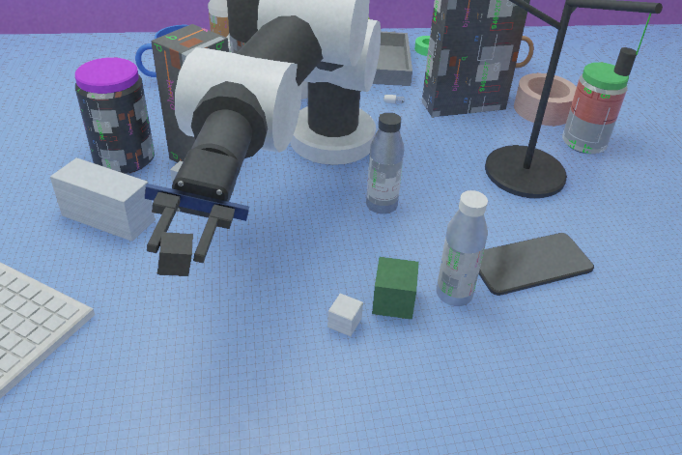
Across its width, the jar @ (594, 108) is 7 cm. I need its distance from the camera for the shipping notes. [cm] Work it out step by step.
Actual size = 7.0 cm (from the question)
Edges: (573, 101), (617, 115)
Size in the image = sqrt((617 - 573)^2 + (115 - 101)^2) = 46 px
Focal length: about 630 px
Distance = focal length * actual size / size in the image = 630 * 7.0 / 46 = 95.9 cm
